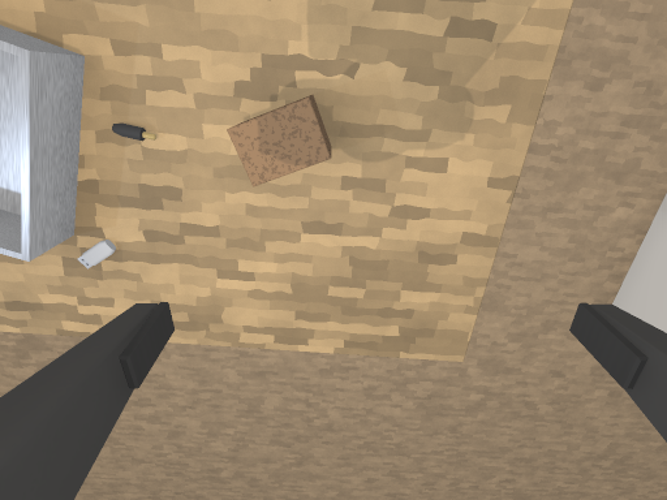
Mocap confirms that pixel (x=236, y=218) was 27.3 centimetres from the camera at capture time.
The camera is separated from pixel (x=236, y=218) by 27.3 centimetres.
